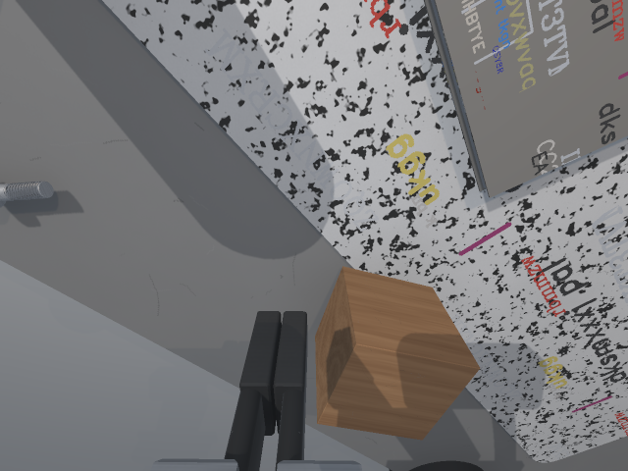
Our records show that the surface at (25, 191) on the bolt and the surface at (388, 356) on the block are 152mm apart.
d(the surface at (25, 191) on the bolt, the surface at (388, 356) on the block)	152mm
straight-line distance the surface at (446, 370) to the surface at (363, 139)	92mm
